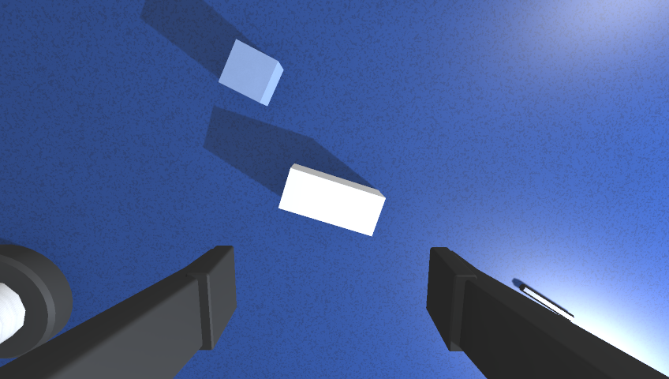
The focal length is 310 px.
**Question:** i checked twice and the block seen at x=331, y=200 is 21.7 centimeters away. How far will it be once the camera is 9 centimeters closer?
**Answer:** 12.7 centimeters.

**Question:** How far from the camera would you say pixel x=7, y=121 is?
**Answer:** 22.7 centimeters.

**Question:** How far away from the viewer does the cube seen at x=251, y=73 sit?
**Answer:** 20 centimeters.

